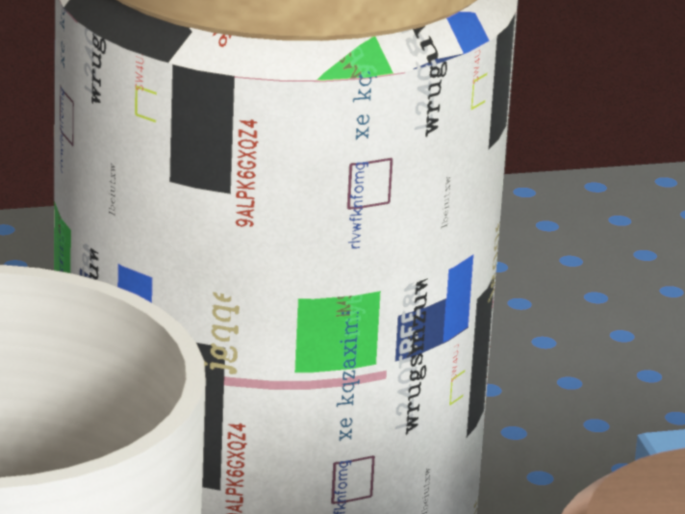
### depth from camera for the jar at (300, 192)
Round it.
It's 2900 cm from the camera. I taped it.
It looks closer to 56 cm, so I'd double-check that 2900 cm.

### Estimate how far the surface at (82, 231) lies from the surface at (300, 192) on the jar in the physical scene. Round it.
5 cm

